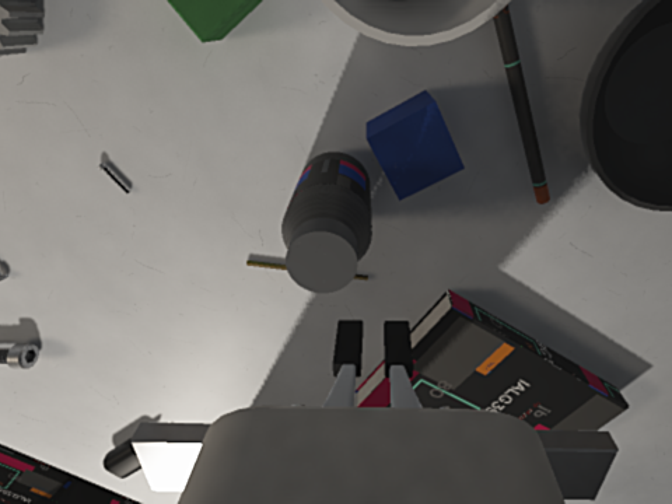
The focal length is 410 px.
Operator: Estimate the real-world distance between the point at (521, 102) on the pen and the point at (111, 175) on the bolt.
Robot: 237 mm
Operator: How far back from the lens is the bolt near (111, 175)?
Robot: 255 mm
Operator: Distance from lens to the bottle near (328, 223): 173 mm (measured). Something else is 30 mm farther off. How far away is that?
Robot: 203 mm
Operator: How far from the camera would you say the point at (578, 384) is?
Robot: 295 mm
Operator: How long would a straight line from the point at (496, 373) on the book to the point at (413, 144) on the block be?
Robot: 187 mm
